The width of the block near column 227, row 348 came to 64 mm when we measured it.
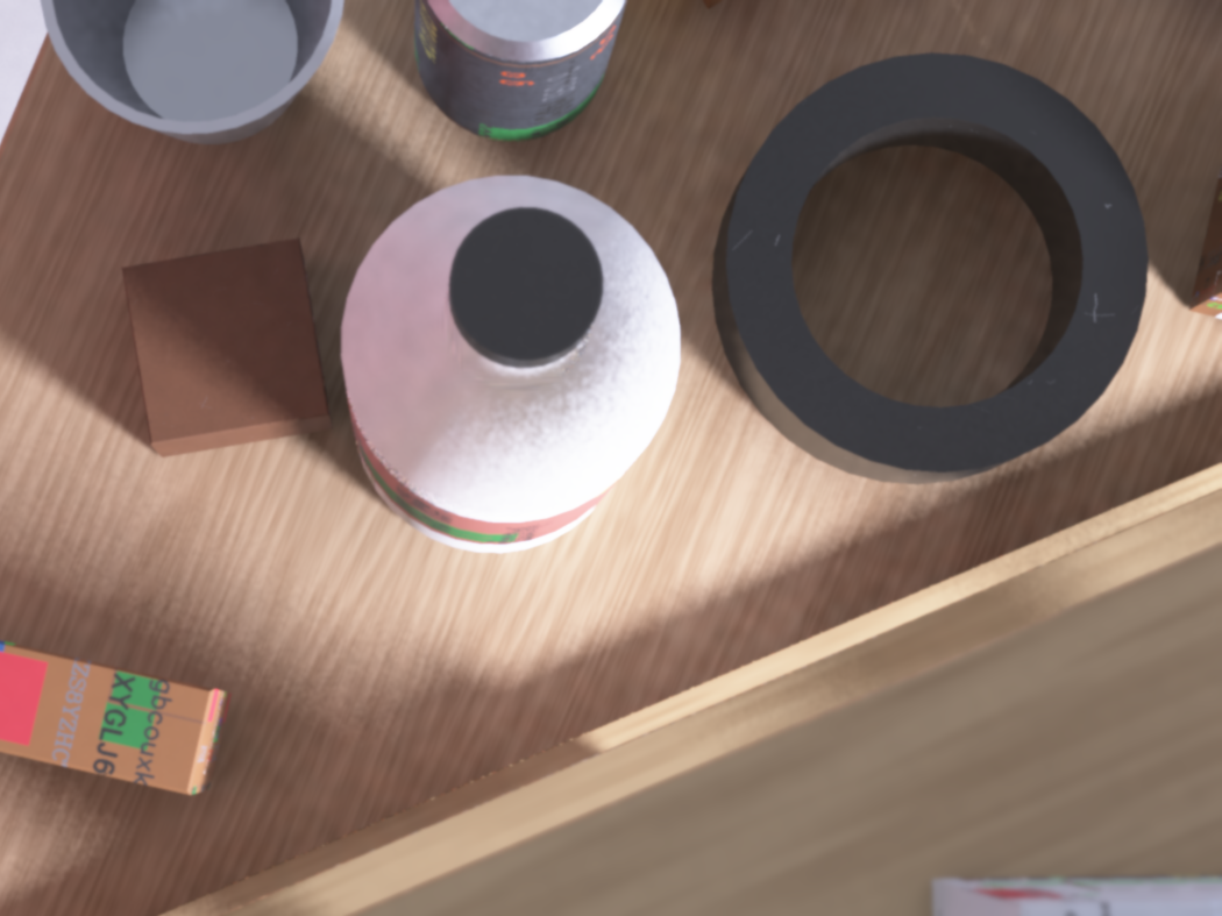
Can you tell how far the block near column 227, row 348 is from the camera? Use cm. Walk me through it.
Physical span: about 6.4 cm (your figure)
Edges: (138, 363), (316, 333)
Apparent span = sqrt((316 - 138)^2 + (363 - 333)^2) = 181 px
Focal length: about 3840 px
Distance = focal length * physical span / apparent span = 3840 * 6.4 / 181 = 135.8 cm
